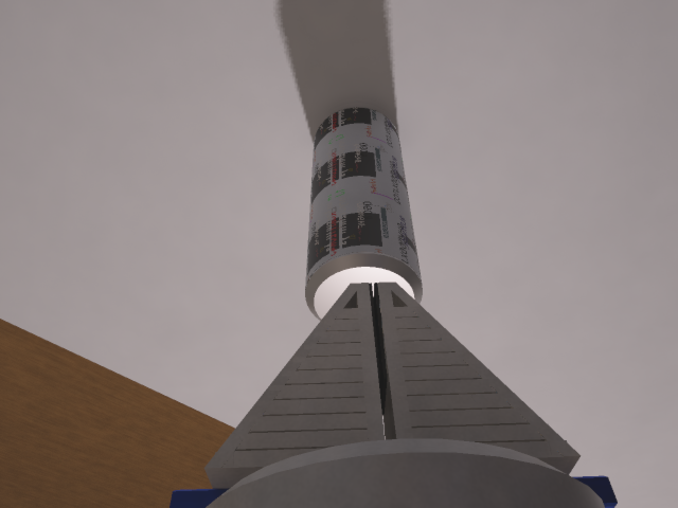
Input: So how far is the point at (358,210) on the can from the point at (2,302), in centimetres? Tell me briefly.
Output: About 34.5 cm apart.
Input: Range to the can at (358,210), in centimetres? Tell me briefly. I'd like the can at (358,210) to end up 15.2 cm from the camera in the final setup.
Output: Maybe 25.1 cm.
